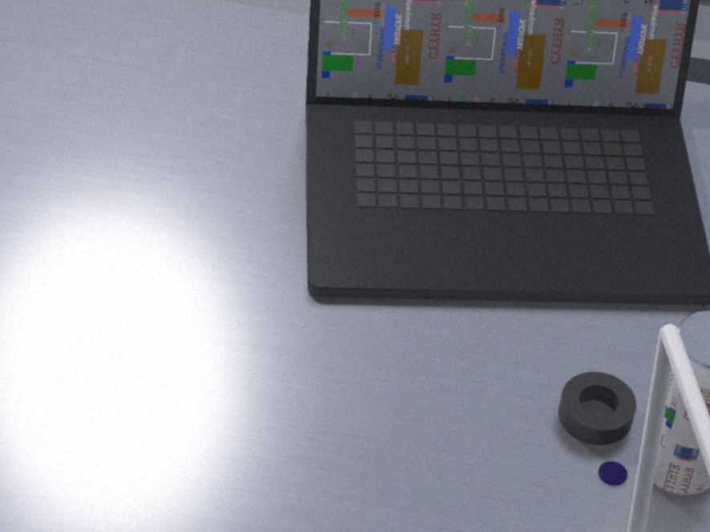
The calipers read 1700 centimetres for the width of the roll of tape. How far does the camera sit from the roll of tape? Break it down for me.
1700 centimetres can't be right, so I'll go by the picture.
Actual size ≈ 5.9 cm
Edges: (560, 400), (633, 416)
Size in the image = √((633 - 560)² + (416 - 400)²) = 75 px
Focal length ≈ 1880 px
Distance from the camera = focal length × actual size / size in the image = 1880 × 5.9 / 75 = 147.9 cm
